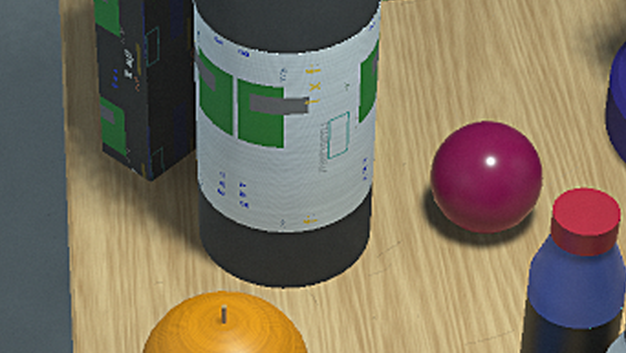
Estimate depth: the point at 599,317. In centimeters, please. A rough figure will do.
113cm
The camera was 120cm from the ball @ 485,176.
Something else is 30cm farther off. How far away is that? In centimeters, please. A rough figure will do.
150cm
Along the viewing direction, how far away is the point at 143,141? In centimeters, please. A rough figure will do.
124cm
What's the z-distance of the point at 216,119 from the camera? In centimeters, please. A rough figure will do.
115cm
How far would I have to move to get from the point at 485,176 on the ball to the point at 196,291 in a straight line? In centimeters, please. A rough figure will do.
15cm
